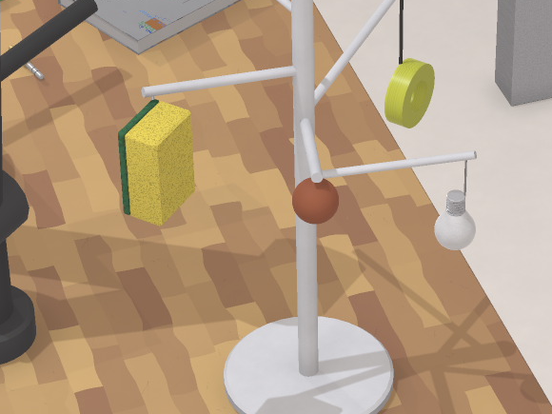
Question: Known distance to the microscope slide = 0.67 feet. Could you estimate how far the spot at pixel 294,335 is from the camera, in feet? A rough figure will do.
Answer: 8 feet

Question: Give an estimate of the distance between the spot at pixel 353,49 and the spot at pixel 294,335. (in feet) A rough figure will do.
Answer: 1 foot

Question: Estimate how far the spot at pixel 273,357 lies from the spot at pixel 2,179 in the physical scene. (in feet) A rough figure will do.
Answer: 1 foot

